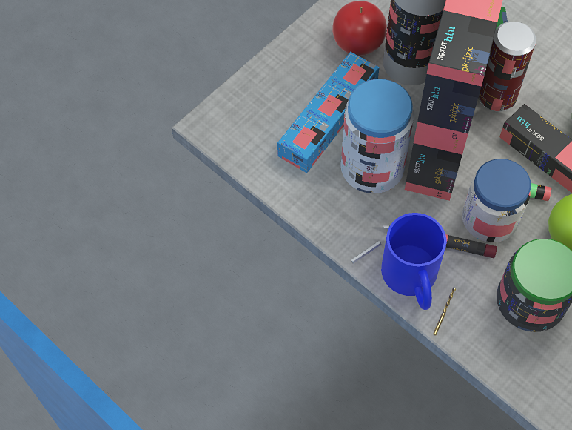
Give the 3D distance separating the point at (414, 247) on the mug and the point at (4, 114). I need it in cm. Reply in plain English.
My estimate is 146.5 cm.
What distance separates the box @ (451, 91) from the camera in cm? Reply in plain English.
Its depth is about 111.7 cm.
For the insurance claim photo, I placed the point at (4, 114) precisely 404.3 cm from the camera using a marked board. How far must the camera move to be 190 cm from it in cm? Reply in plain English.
It works out to 214.3 cm.
